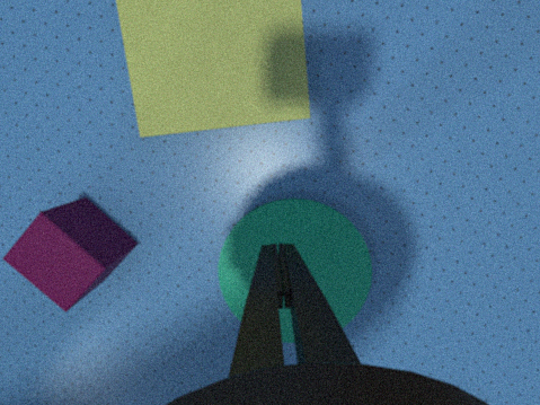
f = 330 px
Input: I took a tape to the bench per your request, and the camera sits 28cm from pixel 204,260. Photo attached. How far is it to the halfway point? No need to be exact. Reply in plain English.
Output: That comes to 14cm.
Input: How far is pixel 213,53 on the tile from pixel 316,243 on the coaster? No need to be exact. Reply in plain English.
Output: I get 16cm.
